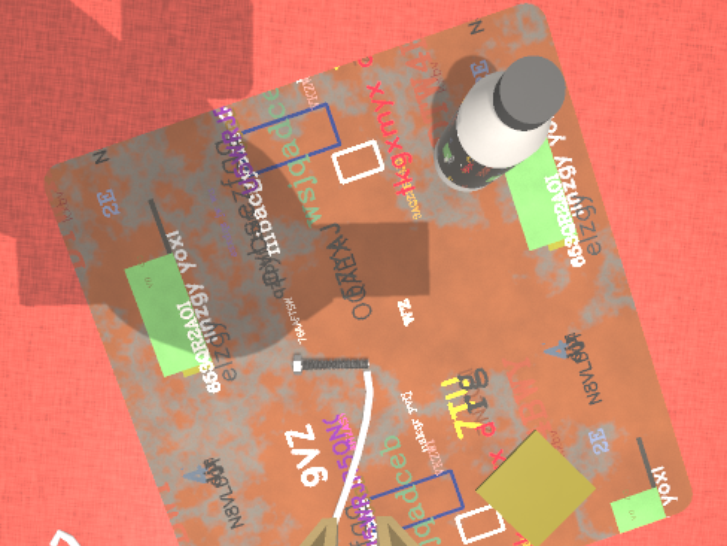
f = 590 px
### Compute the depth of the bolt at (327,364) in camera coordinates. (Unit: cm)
40.7cm.

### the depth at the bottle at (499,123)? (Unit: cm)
29.3cm.

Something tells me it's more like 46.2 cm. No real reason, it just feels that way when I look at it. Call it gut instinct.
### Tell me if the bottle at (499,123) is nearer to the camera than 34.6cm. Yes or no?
Yes.

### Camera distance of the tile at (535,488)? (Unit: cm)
41.5cm.

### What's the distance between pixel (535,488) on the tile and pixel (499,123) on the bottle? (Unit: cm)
26.4cm.

